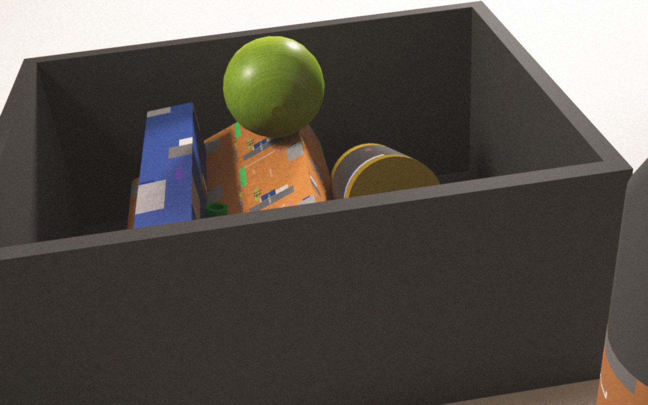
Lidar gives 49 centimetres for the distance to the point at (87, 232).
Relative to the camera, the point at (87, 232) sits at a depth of 49 centimetres.
